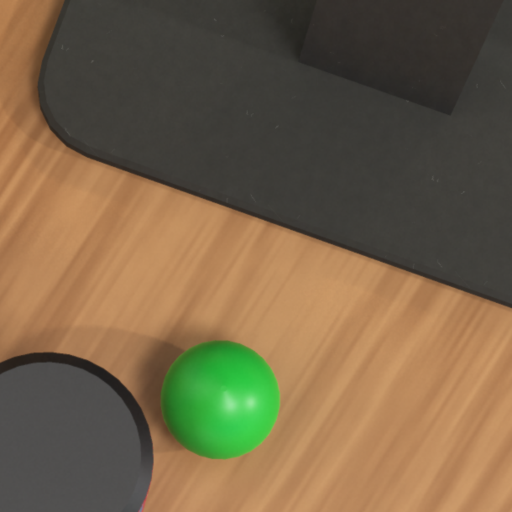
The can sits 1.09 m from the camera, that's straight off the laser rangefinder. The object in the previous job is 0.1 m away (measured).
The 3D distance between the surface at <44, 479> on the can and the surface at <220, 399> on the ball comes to 0.09 m.
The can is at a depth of 1.09 m.
